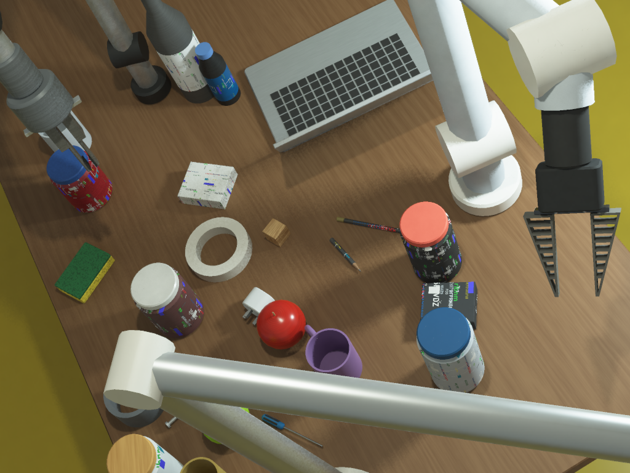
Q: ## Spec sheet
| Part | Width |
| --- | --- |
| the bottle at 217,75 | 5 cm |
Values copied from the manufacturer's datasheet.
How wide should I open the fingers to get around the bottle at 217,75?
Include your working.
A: Real size = 5.0 cm (as stated)
No estimate is needed, so the answer is 5.0 cm.
